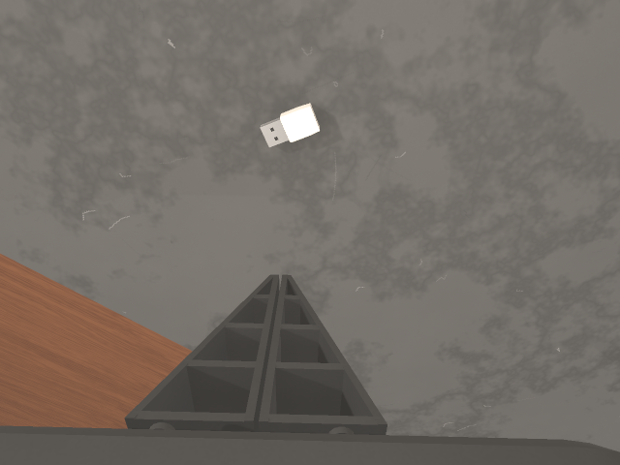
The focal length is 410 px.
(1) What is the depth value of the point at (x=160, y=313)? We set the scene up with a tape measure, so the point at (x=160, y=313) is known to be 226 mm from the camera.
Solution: 226 mm.
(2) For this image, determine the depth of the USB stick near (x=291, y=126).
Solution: About 164 mm.
